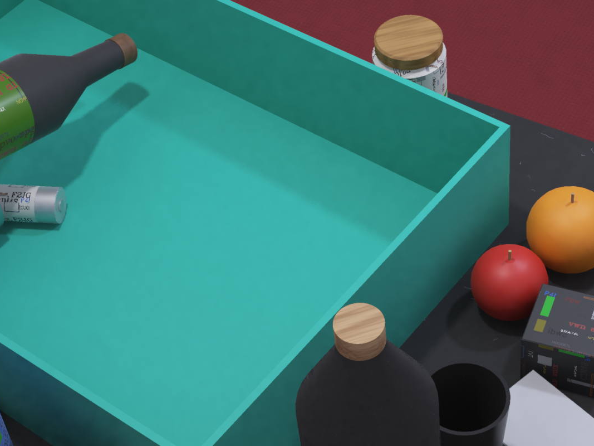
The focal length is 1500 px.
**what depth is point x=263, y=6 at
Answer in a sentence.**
The depth is 3039 millimetres.

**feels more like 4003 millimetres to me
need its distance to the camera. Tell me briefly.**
3039 millimetres.

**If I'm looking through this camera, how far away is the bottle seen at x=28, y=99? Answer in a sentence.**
That's 1300 millimetres.

